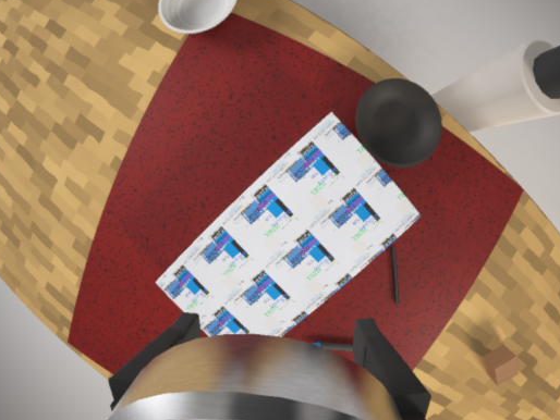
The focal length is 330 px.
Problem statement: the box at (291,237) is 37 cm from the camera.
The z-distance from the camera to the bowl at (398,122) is 38 cm.
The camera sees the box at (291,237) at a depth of 37 cm.
